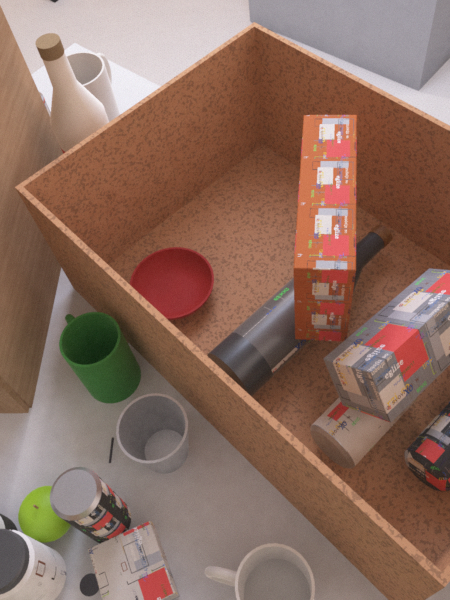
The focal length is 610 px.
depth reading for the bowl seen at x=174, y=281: 0.882 metres
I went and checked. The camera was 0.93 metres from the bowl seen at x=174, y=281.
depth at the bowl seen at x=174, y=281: 0.93 metres
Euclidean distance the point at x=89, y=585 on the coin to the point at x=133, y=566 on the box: 0.068 metres
